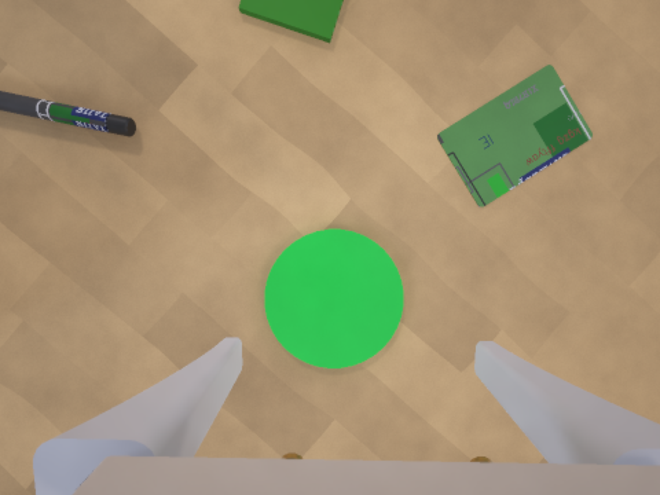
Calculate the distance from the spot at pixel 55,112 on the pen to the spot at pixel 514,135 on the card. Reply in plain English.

It comes to 273 mm.

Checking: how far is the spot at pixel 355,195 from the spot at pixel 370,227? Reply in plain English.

About 22 mm.

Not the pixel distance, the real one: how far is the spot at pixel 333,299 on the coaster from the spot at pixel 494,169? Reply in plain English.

About 129 mm.

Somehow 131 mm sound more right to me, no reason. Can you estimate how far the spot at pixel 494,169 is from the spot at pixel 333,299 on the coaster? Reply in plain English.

129 mm

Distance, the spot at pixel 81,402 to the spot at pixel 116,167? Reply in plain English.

About 145 mm.

